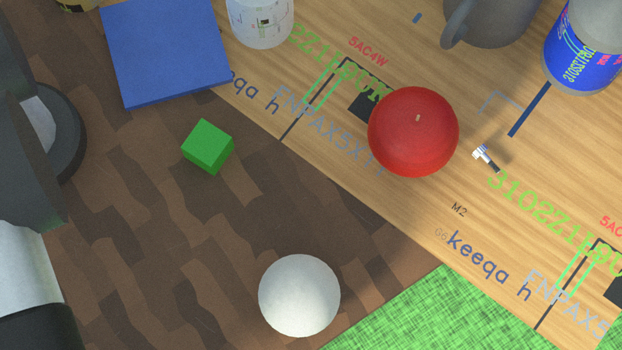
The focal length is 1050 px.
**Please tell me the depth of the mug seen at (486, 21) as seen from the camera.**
Approx. 87.7cm

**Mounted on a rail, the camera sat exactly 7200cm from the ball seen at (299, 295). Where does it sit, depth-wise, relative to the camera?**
About 81.3cm, going by the photo. Is 7200cm a typo?

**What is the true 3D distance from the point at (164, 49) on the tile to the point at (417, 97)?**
Approx. 23.2cm

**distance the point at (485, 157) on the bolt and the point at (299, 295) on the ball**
Approx. 21.1cm

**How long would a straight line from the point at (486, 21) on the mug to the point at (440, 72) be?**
Approx. 7cm

